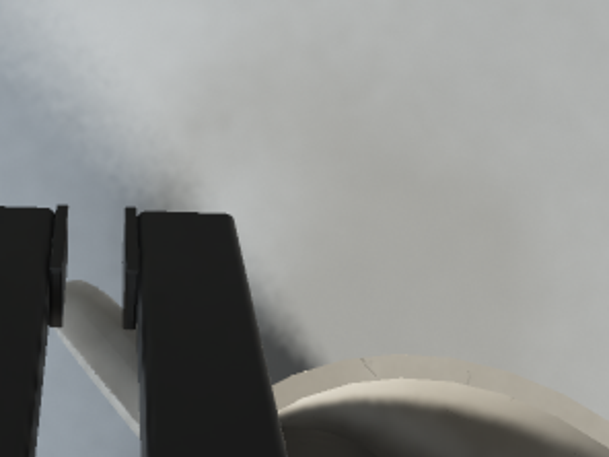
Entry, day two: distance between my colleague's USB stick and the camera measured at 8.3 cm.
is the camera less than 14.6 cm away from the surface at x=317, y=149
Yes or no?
no
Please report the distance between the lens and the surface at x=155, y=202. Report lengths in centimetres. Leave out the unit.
21.8
